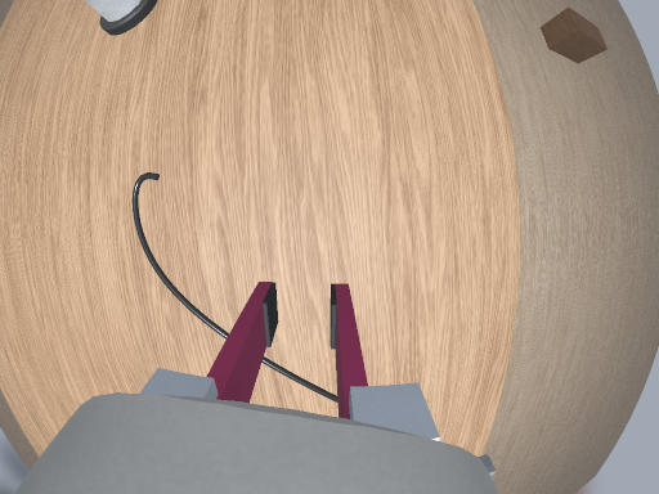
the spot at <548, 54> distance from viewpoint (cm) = 100.8
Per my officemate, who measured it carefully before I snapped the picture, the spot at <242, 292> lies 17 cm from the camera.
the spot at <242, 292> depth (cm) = 17
